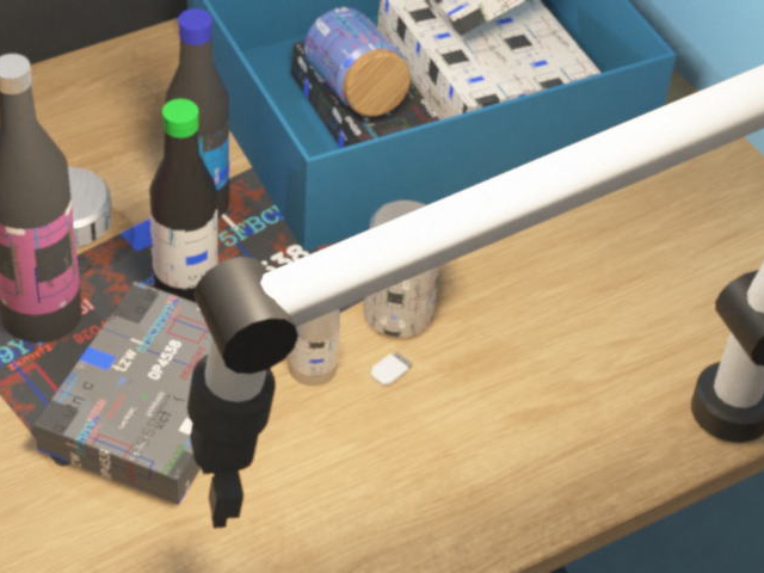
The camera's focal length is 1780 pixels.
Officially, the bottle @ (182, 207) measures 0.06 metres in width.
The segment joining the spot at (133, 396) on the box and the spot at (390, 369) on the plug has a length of 0.24 metres.
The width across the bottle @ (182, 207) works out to 0.06 metres.
